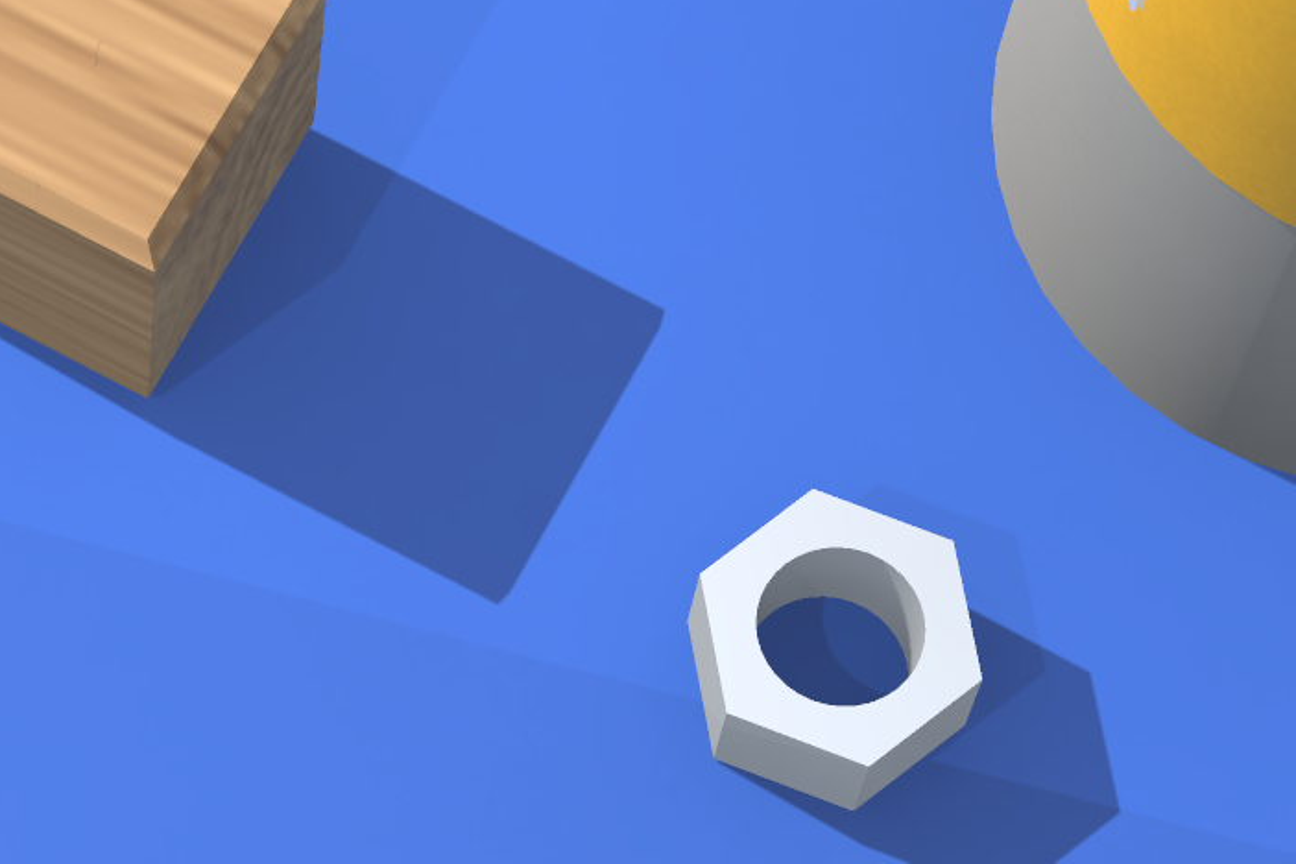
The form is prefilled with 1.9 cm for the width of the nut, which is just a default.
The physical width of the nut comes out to 2.2 cm.
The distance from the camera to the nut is 50.6 cm.
